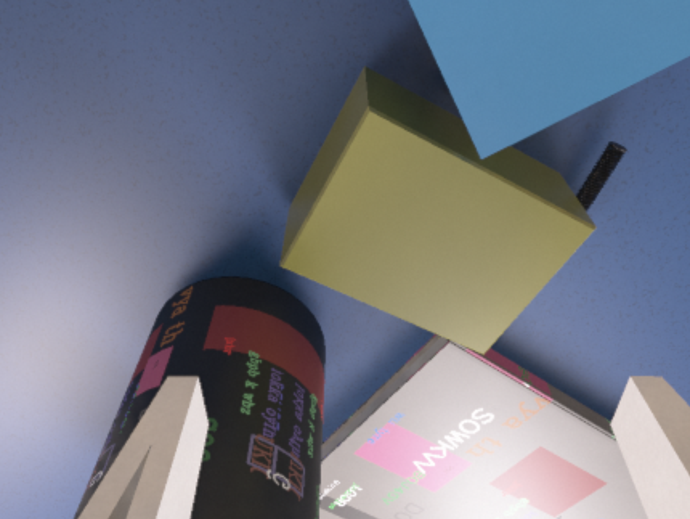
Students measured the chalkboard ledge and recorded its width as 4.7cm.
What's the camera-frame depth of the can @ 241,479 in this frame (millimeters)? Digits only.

143

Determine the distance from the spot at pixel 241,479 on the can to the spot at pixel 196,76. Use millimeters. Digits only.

114

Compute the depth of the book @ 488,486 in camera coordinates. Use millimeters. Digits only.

264

